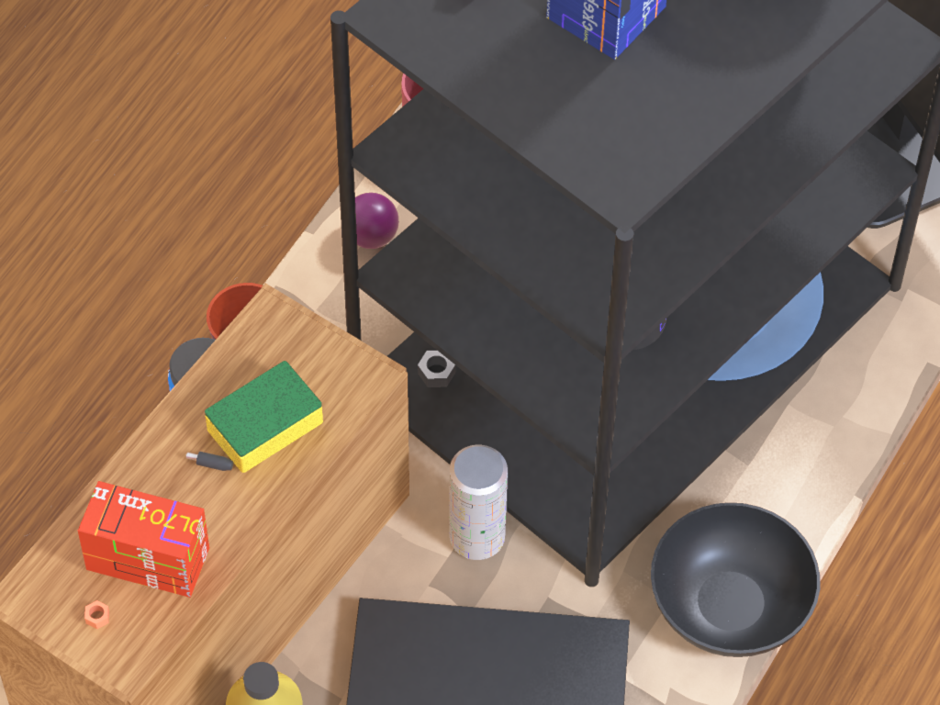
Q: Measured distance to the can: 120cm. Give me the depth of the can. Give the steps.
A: Depth ≈ 120.0 cm, as given
So the depth is 120.0 cm.
